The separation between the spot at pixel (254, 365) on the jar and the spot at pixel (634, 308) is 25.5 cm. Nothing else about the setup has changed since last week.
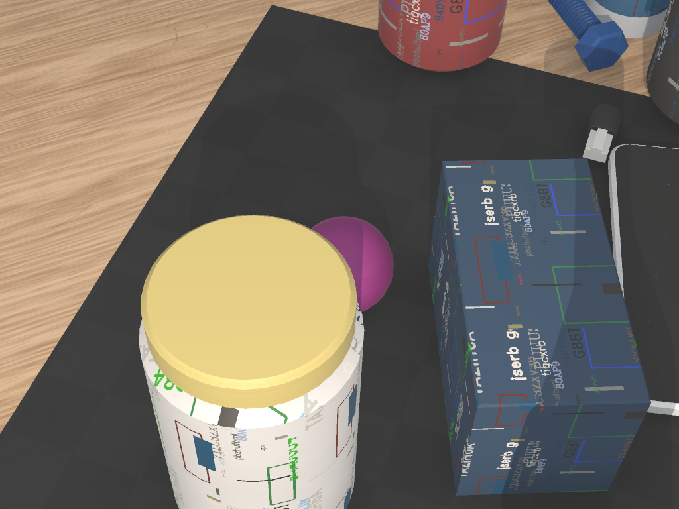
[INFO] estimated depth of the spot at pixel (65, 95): 63 cm
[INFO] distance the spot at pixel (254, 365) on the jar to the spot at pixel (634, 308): 25.5 cm
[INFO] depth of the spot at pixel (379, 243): 50.5 cm
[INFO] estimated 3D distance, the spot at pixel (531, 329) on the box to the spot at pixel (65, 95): 34.2 cm
